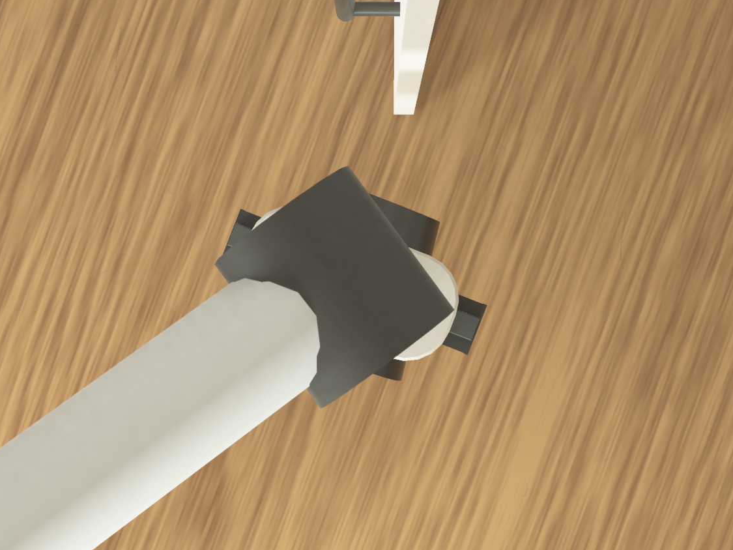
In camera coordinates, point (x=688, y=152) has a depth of 123.6 centimetres.
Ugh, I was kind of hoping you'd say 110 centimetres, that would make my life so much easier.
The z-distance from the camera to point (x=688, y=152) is 123.6 centimetres.
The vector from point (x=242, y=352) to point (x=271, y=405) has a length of 2.6 centimetres.
